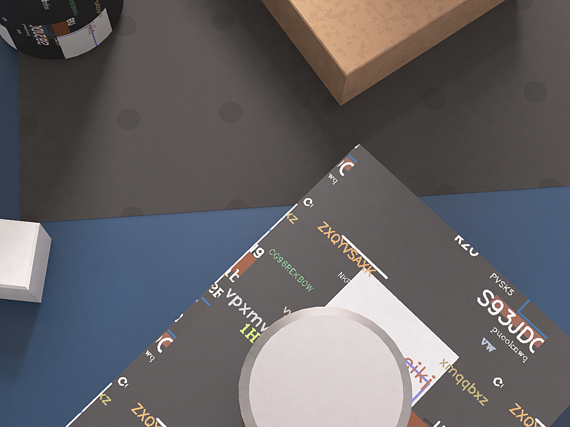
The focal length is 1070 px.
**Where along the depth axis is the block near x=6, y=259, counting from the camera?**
52.8 cm.

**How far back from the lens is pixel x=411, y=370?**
52.6 cm.

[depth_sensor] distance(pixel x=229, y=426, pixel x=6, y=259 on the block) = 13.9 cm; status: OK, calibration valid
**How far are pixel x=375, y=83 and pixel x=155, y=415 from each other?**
22 cm.

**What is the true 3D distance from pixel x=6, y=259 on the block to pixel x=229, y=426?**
13.9 cm.

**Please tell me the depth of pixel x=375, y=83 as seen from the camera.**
59.7 cm.

